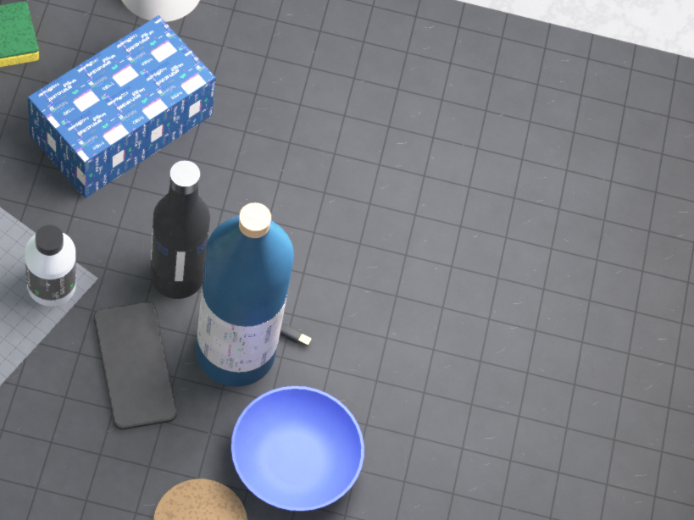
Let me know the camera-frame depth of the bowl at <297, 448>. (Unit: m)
2.15 metres.
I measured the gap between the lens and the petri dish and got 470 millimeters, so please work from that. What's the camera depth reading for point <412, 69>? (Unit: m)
2.39 metres.
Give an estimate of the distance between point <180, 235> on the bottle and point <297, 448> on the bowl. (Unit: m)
0.27 metres.
